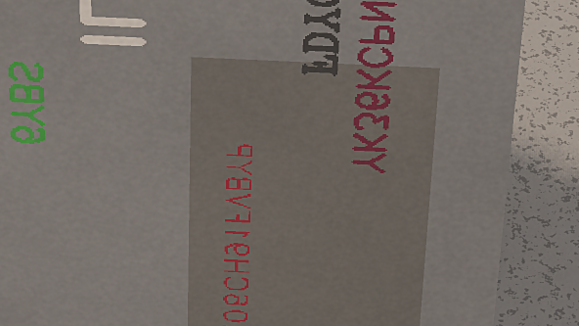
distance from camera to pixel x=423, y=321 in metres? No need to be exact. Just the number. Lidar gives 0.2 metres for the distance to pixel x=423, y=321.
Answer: 0.2
